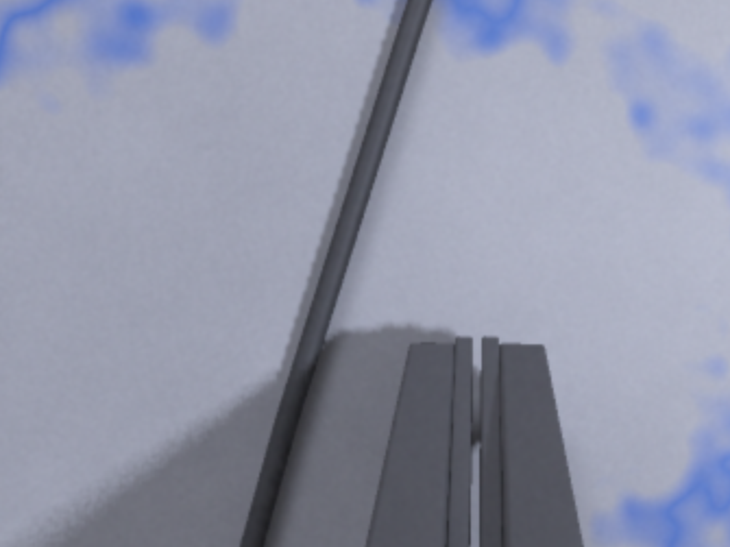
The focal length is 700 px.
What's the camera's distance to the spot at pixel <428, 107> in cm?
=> 9.9
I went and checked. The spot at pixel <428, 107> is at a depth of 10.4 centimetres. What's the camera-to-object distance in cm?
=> 10.4
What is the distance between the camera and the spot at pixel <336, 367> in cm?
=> 10.8
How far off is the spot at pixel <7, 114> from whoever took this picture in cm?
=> 10.6
